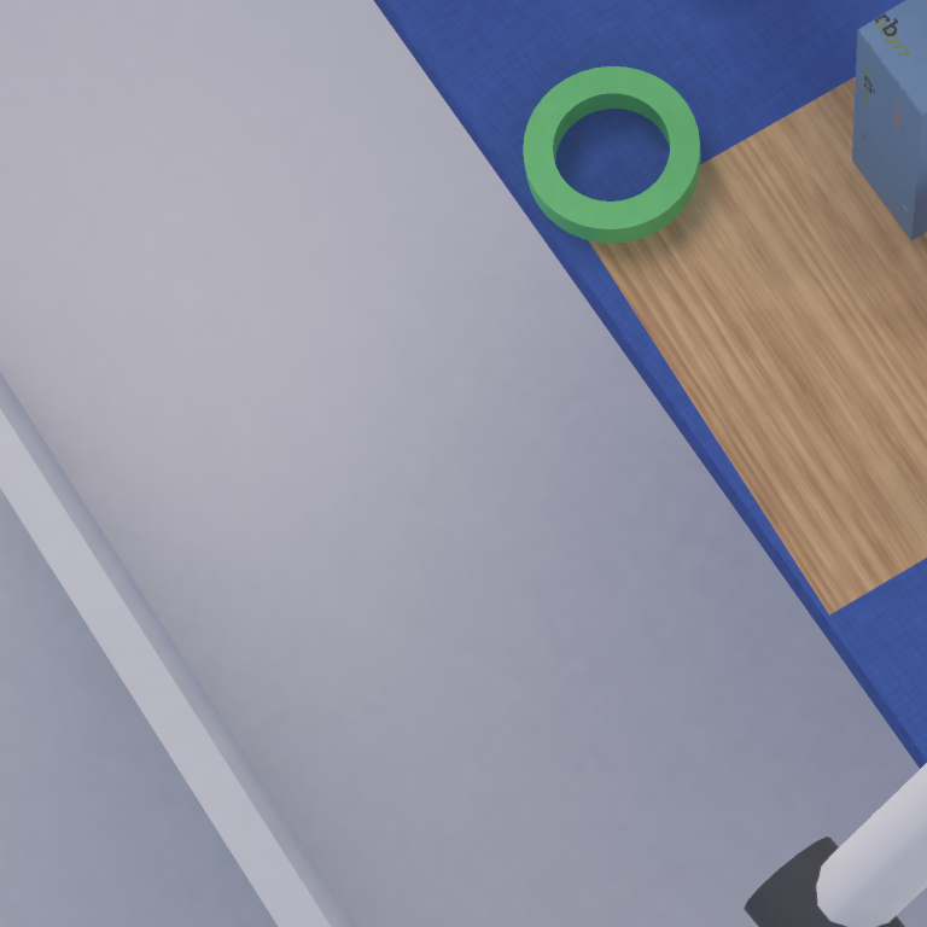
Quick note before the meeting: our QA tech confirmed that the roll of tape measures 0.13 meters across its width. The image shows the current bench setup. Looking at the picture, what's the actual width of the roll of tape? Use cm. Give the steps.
True size = 13.0 cm (your figure)
There's nothing to calculate: the width is 13.0 cm.
